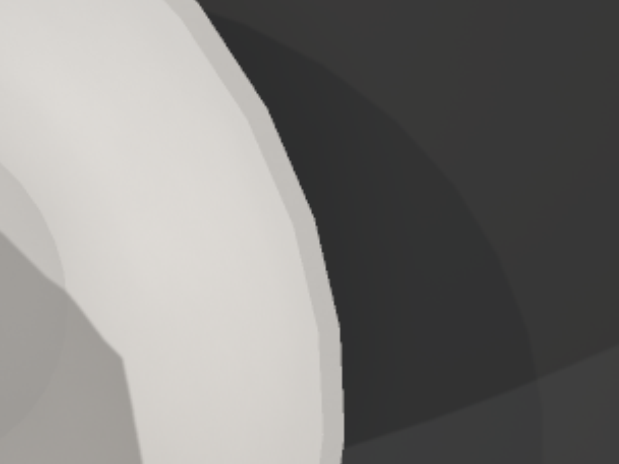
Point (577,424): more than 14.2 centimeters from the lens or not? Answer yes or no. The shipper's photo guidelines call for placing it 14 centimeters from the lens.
Yes
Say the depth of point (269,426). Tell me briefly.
Its depth is about 15.5 centimeters.
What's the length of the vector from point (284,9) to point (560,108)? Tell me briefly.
Looks like 5.5 centimeters.
